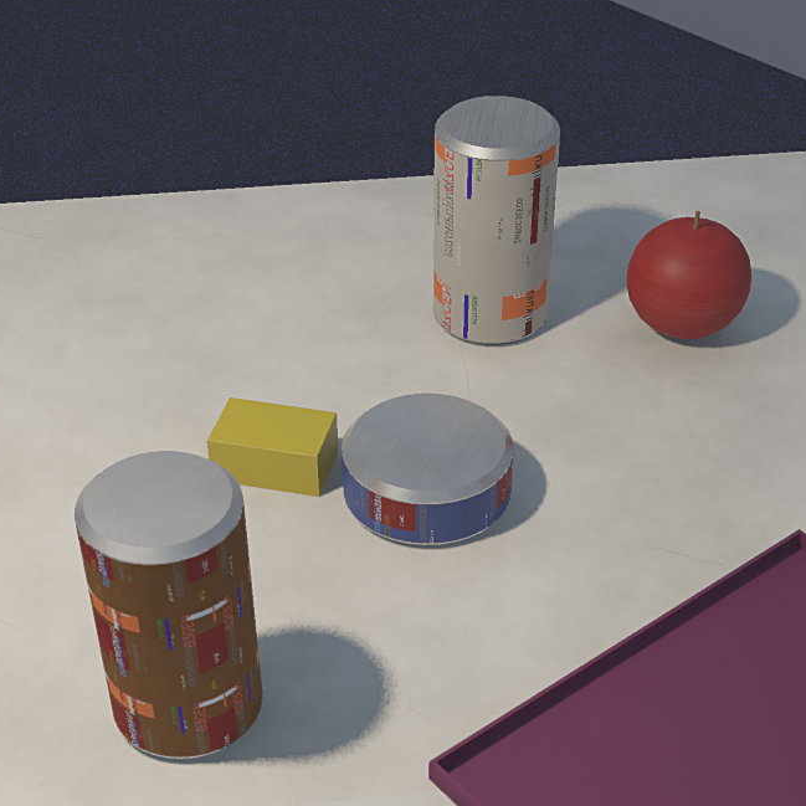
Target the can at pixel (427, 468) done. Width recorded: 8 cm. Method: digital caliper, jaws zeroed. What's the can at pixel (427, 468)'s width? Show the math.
Actual size = 8.0 cm (your figure)
So the width is 8.0 cm.
